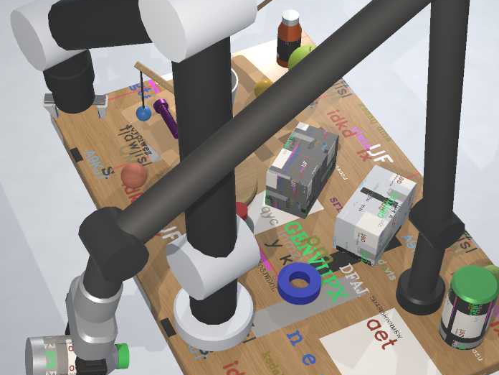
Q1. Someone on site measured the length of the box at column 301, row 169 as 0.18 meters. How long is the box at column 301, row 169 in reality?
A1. 0.18 meters

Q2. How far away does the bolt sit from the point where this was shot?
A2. Approx. 2.28 meters

